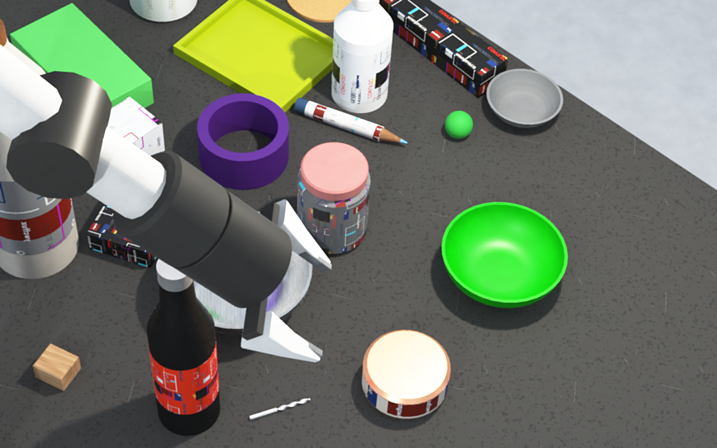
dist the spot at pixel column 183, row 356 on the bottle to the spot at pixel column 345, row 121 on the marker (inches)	17.3
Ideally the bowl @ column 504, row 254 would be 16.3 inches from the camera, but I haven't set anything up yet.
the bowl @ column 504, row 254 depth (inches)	57.8
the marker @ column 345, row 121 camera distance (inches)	61.5
